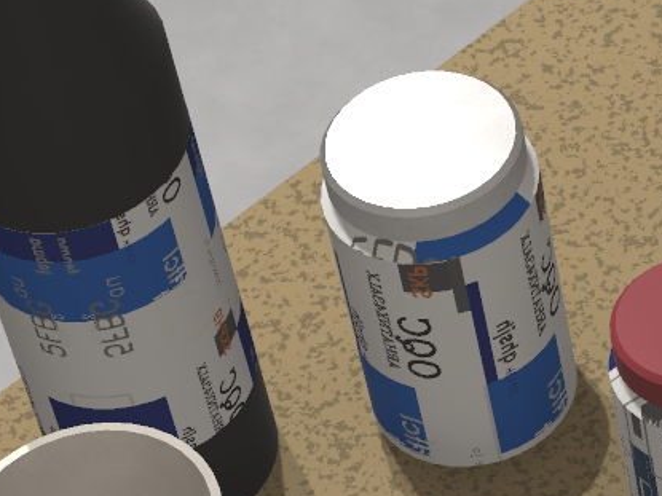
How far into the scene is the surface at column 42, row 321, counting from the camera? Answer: 1.104 metres
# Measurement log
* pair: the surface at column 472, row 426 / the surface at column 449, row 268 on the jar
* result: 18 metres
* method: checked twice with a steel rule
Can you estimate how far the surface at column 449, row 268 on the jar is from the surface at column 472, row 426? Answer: Roughly 0.075 metres. The 18 metres figure must have the wrong number or unit.
